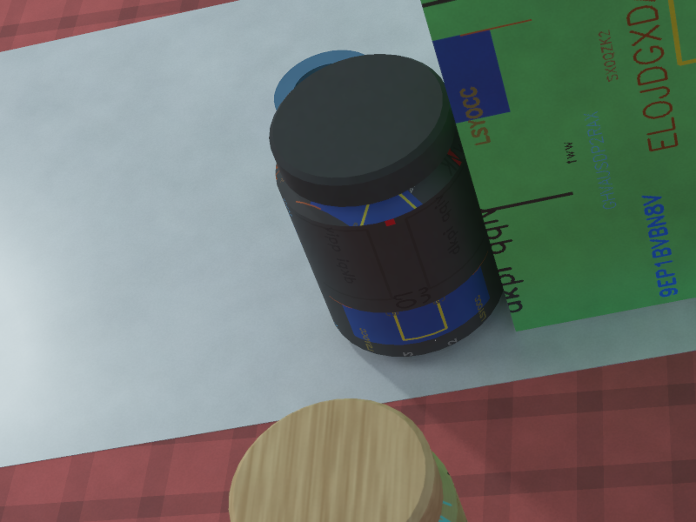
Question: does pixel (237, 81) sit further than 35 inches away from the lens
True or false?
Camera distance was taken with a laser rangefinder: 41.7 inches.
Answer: true

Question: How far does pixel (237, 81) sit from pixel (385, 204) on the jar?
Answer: 12 inches

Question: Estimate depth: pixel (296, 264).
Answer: 36.9 inches

